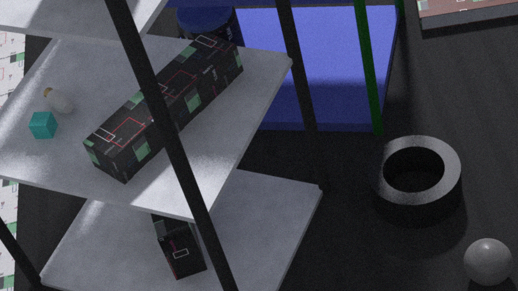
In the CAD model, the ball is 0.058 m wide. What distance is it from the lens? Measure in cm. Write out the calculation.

Actual size = 5.8 cm (as stated)
Edge pixels: (464, 262), (512, 262)
Size in the image = 512 - 464 = 48 px
Focal length ≈ 920 px
Depth = focal length * actual size / size in the image = 920 * 5.8 / 48 = 111.2 cm
